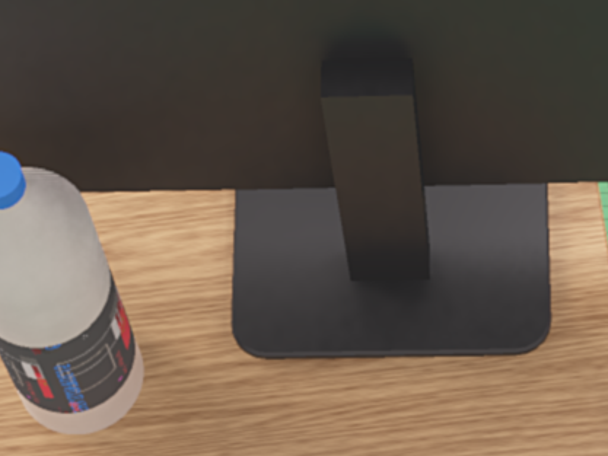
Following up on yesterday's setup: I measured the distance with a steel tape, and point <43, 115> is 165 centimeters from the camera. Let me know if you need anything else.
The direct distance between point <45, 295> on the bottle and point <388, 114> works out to 23 centimeters.
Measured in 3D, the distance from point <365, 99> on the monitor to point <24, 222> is 22 centimeters.
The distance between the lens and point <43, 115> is 165 centimeters.
